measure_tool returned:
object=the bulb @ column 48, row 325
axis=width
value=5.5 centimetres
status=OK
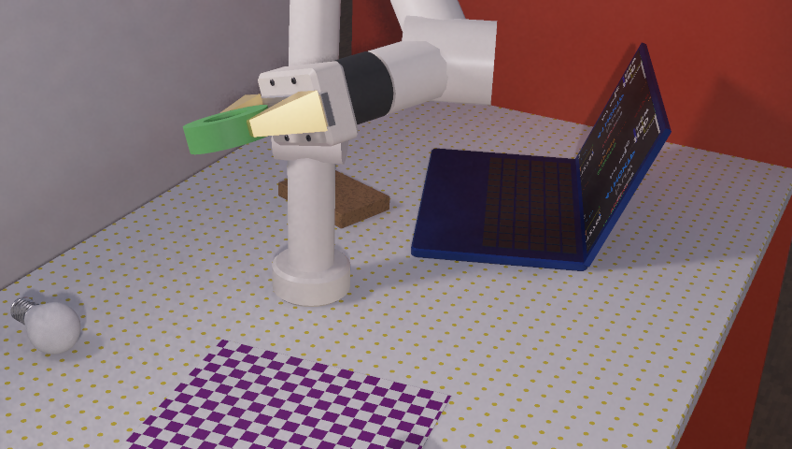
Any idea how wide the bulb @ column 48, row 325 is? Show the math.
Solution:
Real size ~ 5.5 cm (as stated)
There's nothing to calculate: the width is 5.5 cm.
